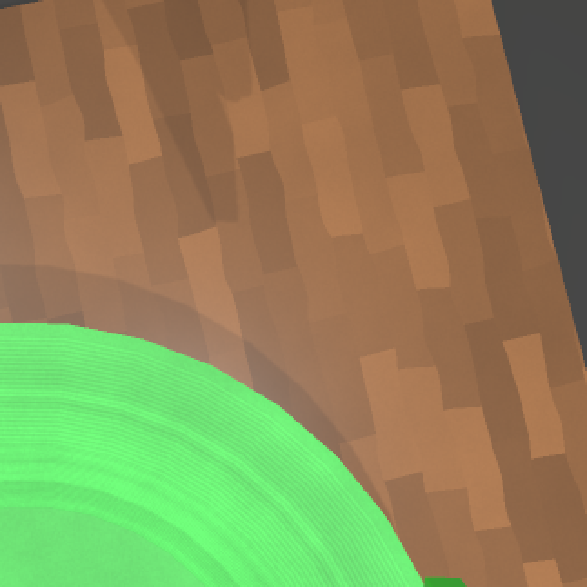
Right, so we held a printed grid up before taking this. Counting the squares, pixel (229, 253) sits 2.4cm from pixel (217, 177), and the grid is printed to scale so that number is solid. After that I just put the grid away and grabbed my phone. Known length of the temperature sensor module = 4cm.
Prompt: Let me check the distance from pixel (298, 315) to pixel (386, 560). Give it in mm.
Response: ~76 mm

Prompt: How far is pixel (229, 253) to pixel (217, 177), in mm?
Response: 24 mm

